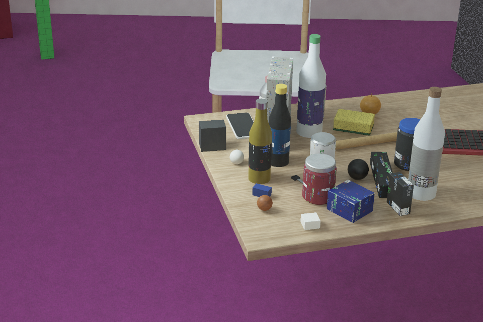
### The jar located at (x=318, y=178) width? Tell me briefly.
Approximately 0.08 metres.

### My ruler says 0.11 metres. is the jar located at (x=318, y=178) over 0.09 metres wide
Yes

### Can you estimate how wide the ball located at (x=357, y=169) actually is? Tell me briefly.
0.07 metres wide.

